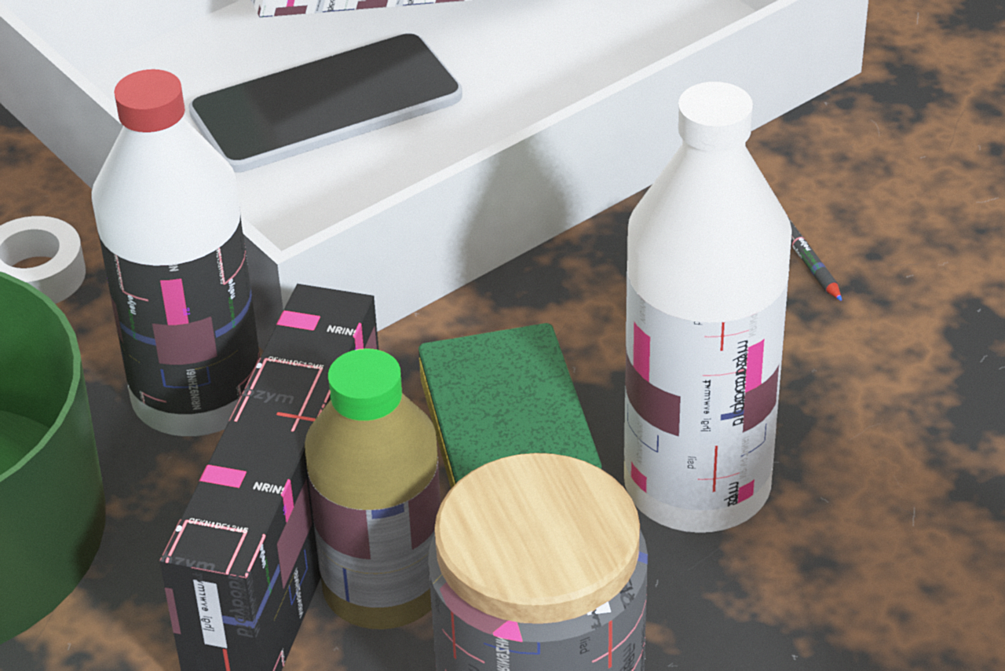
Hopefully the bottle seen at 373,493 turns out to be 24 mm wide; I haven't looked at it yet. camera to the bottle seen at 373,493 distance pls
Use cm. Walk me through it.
Real span ~ 5.6 cm
Endpoints: (310, 493), (439, 484)
Span in pixels = sqrt((439 - 310)**2 + (493 - 484)**2) = 129 px
Focal length ~ 2240 px
Distance = focal length * real span / span in pixels = 2240 * 5.6 / 129 = 97.2 cm
